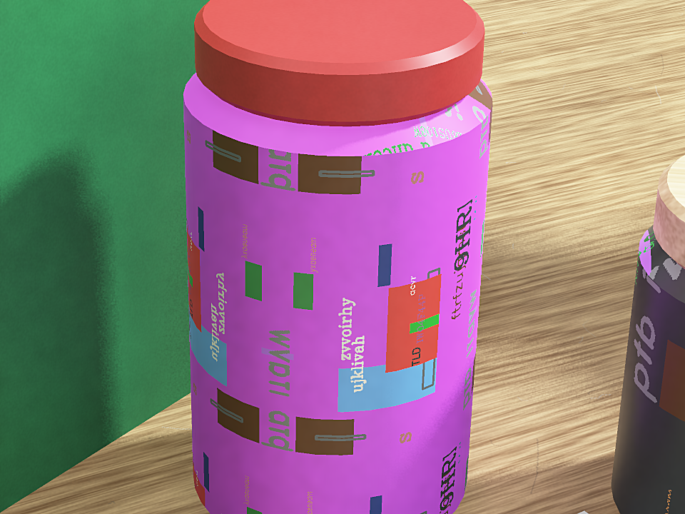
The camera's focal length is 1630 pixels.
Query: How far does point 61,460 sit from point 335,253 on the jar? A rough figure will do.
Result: Straight line: 0.12m.
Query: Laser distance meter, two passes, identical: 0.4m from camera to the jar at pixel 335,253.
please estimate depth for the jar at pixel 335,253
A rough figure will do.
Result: It's 0.4m.
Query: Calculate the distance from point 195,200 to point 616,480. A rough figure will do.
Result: I get 0.15m.
